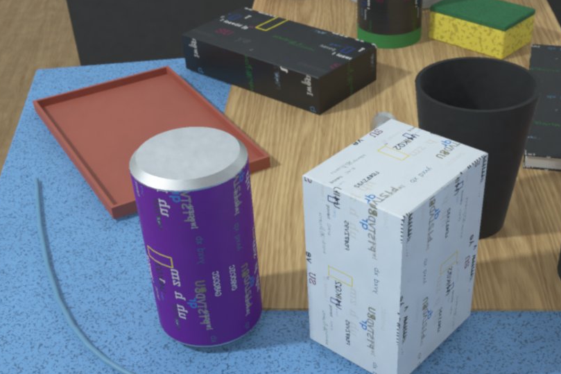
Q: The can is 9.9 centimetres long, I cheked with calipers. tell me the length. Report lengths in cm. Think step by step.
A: Real span = 9.9 cm, as given
There's nothing to calculate: the length is 9.9 cm.
